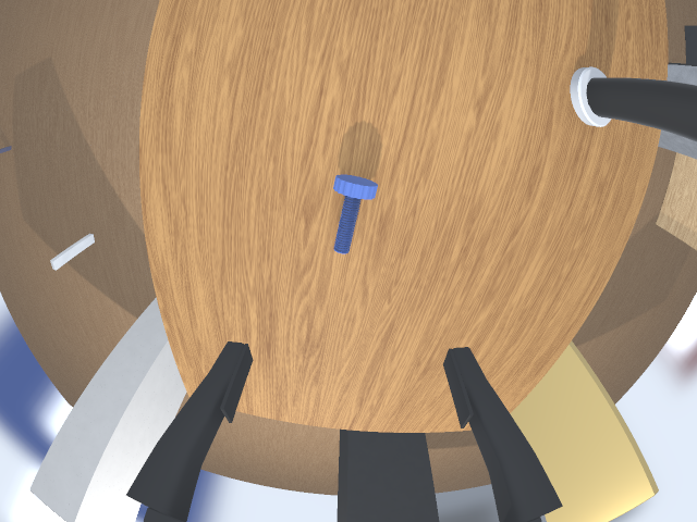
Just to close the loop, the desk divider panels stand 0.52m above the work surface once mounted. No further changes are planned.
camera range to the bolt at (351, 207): 0.3m
